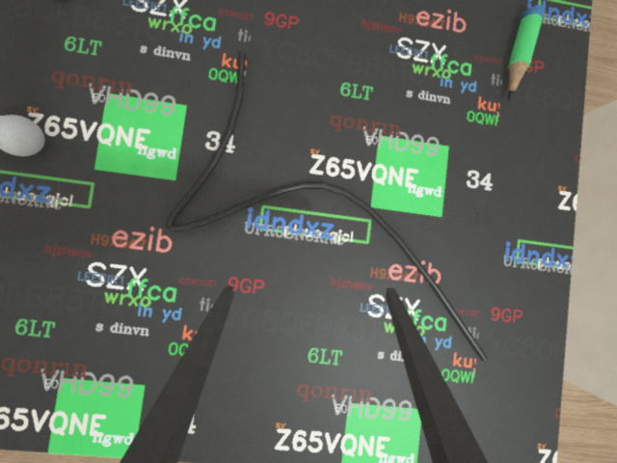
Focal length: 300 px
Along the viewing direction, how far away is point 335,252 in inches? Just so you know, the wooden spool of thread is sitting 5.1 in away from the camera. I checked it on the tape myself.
It's about 10 in away.
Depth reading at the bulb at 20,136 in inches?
Roughly 8.4 in.
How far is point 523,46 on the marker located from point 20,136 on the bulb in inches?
Close to 16.2 in.
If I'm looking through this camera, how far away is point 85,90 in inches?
The camera is 9.6 in from point 85,90.
